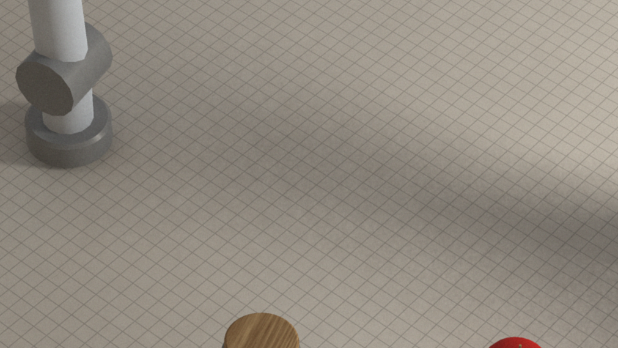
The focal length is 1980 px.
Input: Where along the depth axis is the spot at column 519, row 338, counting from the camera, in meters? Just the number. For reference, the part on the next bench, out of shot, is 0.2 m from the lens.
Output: 1.9
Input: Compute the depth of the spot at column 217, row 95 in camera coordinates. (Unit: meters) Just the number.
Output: 2.2
